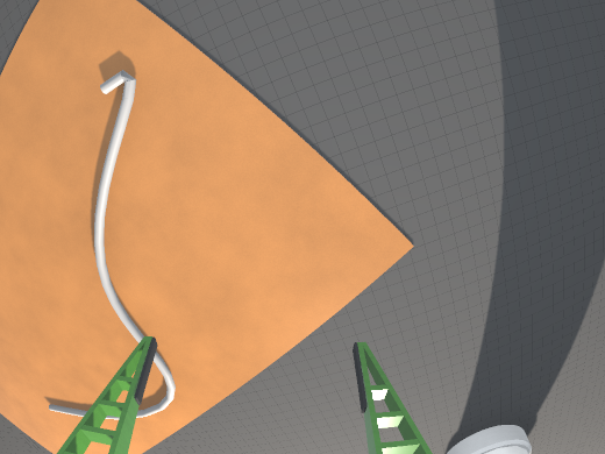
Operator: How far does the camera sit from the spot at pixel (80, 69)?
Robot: About 175 mm
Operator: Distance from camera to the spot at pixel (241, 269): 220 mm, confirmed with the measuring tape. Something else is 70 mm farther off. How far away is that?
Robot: 290 mm
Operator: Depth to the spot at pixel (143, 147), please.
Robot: About 193 mm
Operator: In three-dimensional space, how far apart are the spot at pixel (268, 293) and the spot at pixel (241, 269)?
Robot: About 23 mm
